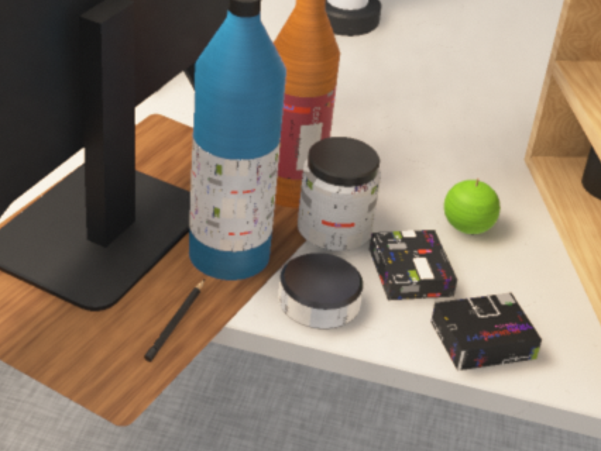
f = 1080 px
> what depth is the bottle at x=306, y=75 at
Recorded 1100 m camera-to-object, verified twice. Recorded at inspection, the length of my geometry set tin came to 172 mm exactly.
I think there's been a mix-up: it looks like 1136 mm, not 1100 m.
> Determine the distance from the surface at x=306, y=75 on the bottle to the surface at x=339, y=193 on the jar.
The distance is about 130 mm.
